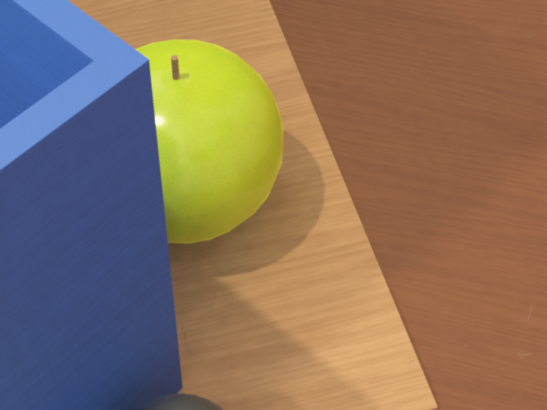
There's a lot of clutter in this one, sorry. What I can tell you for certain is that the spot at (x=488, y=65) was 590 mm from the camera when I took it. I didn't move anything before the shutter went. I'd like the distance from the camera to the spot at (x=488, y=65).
590 mm
